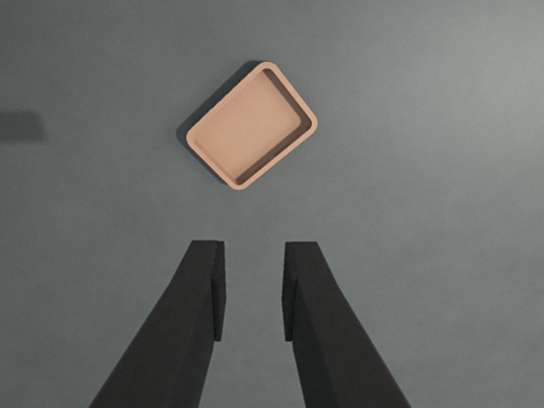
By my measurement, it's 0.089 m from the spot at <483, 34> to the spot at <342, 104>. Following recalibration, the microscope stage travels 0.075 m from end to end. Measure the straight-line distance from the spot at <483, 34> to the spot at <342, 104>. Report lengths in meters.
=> 0.089 m
